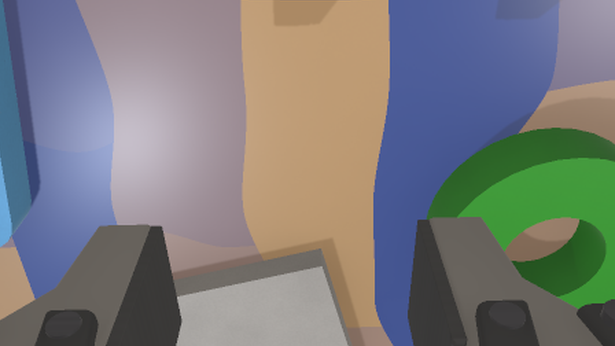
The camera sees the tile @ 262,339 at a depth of 20 cm.
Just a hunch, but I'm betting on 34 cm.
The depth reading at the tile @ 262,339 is 20 cm.
